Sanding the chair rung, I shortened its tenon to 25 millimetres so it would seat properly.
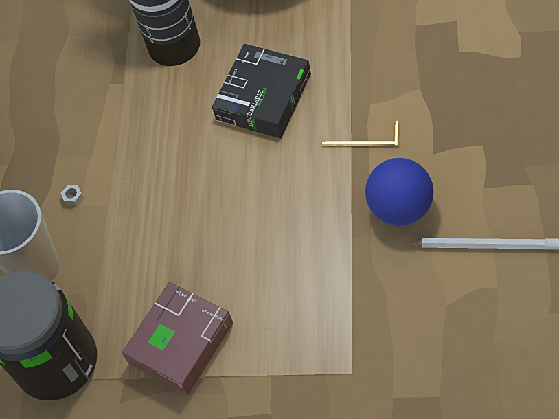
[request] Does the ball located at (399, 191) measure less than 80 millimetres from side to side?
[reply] yes
